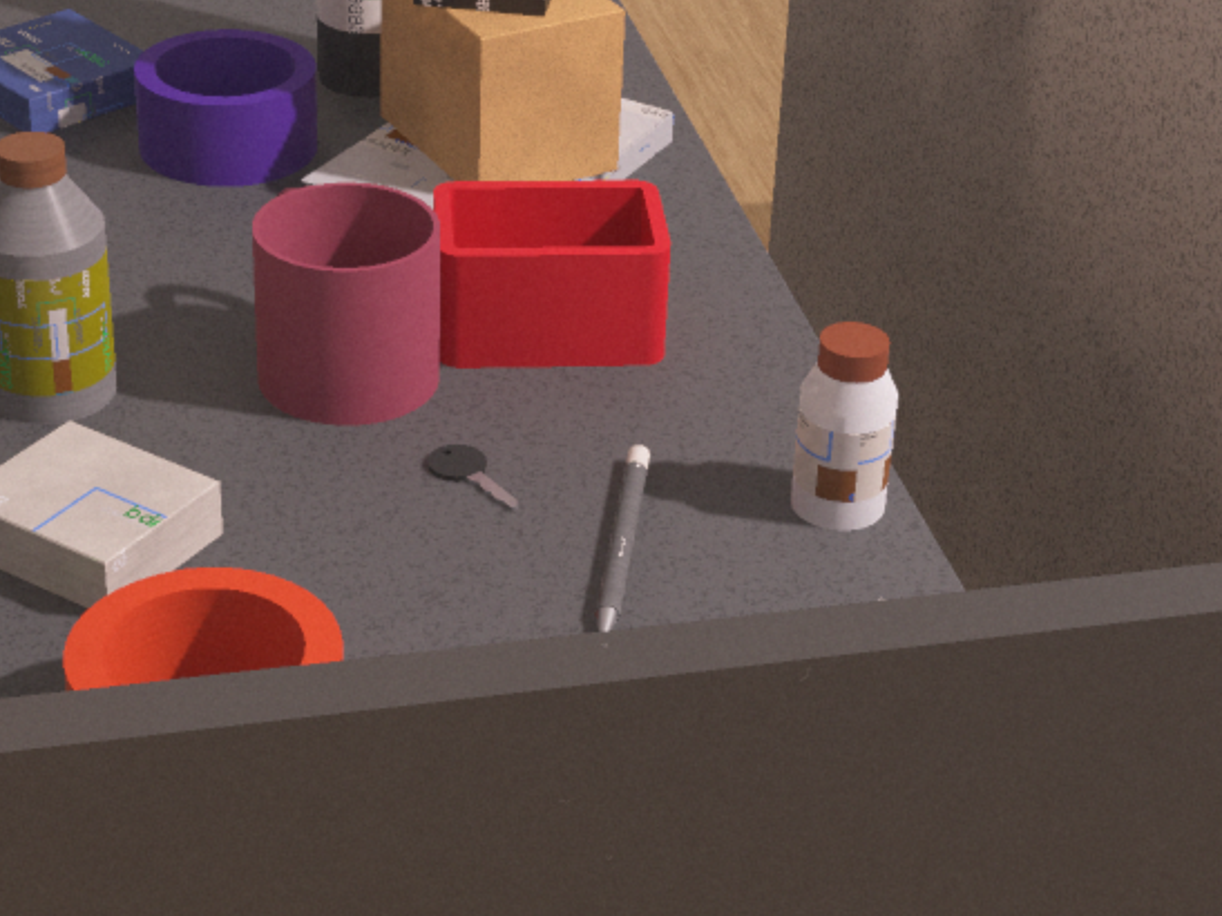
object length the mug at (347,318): 118 millimetres
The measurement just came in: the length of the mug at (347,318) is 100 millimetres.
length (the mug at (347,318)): 100 millimetres
